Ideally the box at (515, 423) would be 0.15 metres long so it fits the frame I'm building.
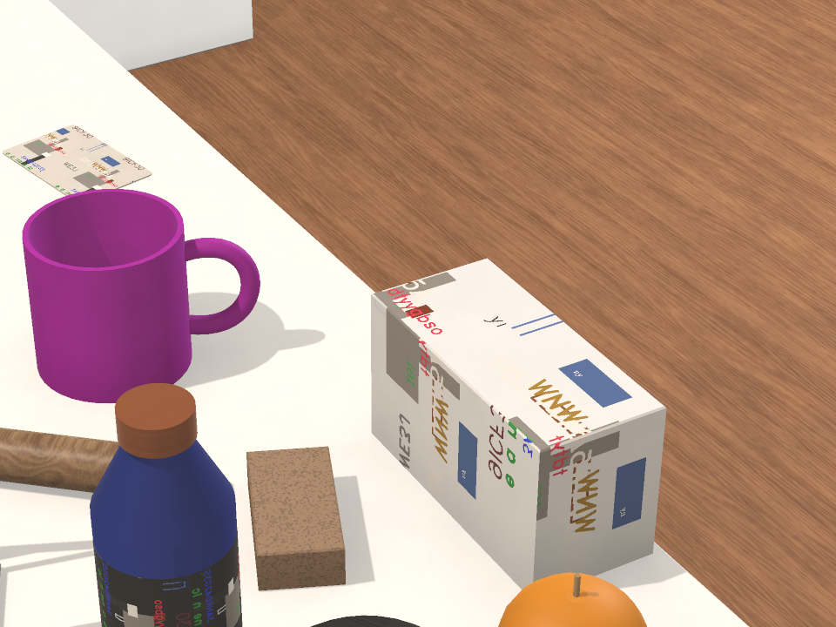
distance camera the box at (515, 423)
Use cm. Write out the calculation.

True size ≈ 16.8 cm
Edge pixels: (392, 288), (648, 555)
Size in the image = √((648 - 392)² + (555 - 288)²) = 370 px
Focal length ≈ 1980 px
Distance = focal length × true size / size in the image = 1980 × 16.8 / 370 = 89.9 cm
